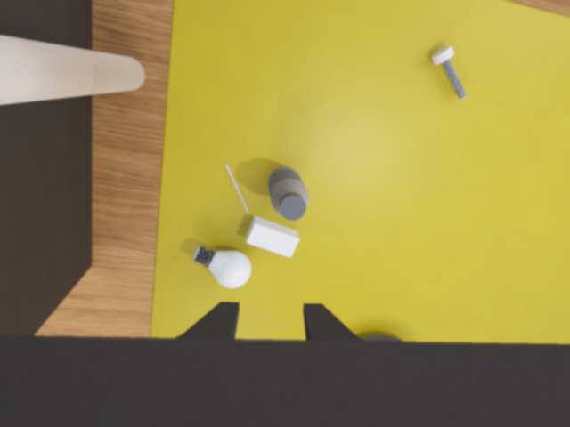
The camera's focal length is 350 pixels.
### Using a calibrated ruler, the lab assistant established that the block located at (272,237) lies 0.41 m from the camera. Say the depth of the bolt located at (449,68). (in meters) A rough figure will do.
0.37 m

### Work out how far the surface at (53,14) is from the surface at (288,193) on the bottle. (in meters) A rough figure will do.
0.65 m

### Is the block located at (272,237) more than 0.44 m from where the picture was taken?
no

